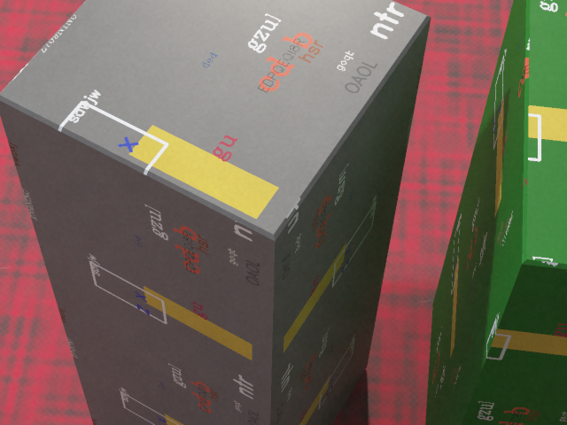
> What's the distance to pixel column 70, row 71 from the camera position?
10.2 inches
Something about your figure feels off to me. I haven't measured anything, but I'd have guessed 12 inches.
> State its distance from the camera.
10.2 inches
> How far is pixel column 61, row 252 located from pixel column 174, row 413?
3 inches
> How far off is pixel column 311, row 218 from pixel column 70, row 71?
2.5 inches
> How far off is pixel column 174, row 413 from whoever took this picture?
13.9 inches
